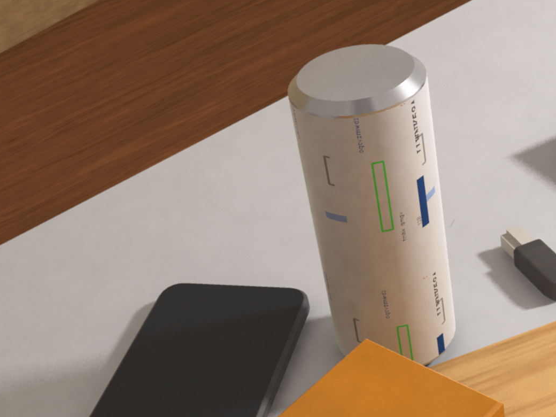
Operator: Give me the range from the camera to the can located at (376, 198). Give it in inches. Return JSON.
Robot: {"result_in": 15.5}
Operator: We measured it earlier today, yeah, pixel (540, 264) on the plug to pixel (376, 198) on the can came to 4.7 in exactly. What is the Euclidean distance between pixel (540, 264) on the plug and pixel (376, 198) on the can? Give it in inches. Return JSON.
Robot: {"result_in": 4.7}
